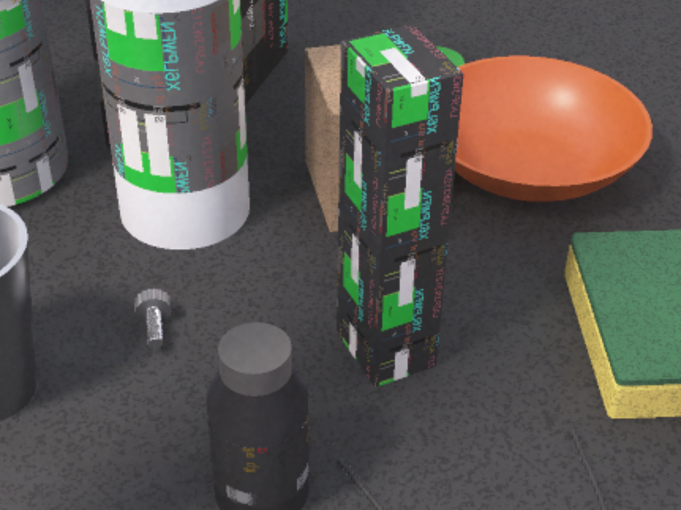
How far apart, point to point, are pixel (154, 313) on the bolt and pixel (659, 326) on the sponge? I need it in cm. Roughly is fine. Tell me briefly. It comes to 26 cm.
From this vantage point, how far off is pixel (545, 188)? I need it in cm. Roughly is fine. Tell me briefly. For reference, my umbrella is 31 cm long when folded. I'd say 67 cm.
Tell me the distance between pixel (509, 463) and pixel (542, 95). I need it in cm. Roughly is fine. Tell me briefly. The distance is about 30 cm.
